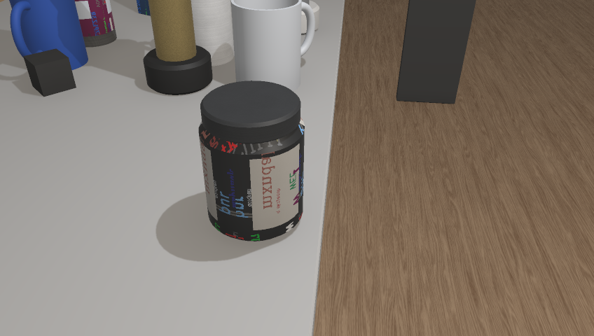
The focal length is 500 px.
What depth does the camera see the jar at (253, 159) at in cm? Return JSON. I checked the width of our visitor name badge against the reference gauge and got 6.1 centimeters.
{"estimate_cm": 31.8}
